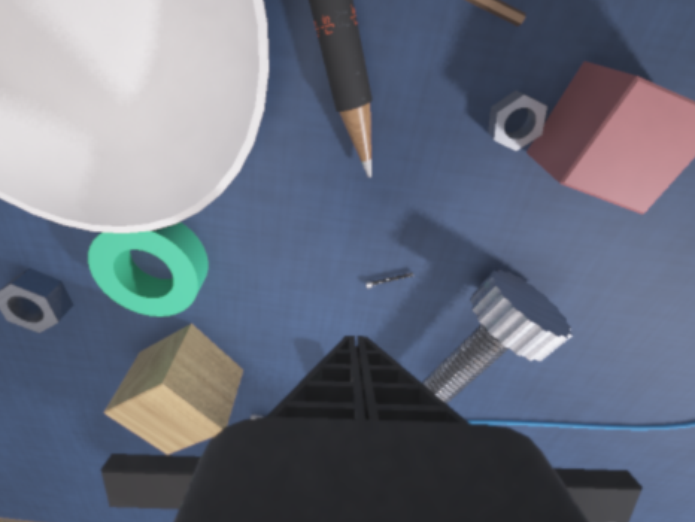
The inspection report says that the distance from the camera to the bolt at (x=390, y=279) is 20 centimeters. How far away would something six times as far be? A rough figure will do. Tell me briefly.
It works out to 120 centimeters.
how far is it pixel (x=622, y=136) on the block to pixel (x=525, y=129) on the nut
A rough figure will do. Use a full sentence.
The segment joining pixel (x=622, y=136) on the block and pixel (x=525, y=129) on the nut has a length of 4 centimeters.
